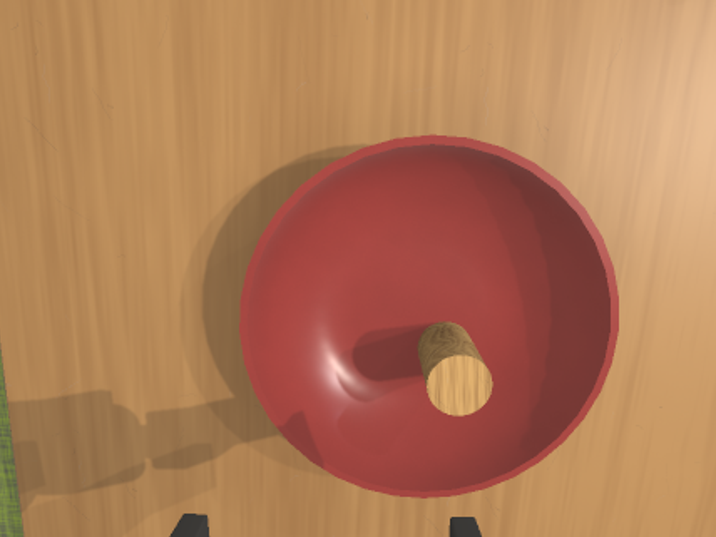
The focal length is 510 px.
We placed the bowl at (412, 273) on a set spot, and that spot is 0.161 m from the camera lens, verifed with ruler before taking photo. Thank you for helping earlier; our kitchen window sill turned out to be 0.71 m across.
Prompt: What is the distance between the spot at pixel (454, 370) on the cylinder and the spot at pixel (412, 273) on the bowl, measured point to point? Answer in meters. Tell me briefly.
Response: 0.037 m

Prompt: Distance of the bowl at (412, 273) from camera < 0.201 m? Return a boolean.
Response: true

